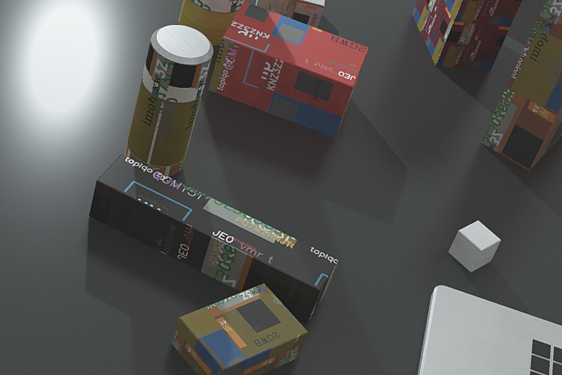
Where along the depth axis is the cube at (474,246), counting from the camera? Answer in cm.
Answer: ~113.7 centimeters
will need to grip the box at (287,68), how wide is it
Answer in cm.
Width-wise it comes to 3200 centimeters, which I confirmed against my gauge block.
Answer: It looks closer to 13.3 centimeters, so I'd double-check that 3200 centimeters.
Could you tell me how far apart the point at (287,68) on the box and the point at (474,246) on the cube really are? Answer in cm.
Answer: ~24.5 centimeters
